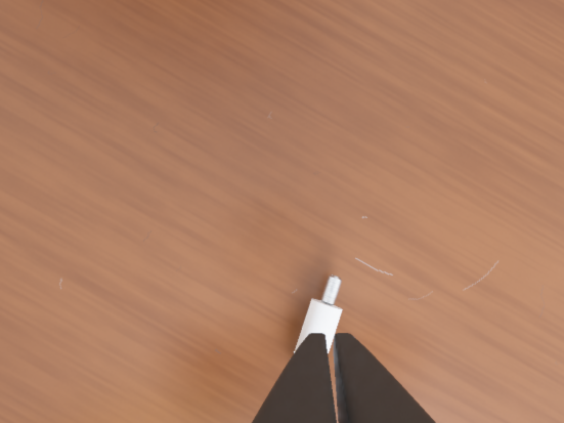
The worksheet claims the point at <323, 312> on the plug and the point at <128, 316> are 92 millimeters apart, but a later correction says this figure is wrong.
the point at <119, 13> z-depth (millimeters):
172
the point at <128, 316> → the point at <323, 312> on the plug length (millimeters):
74
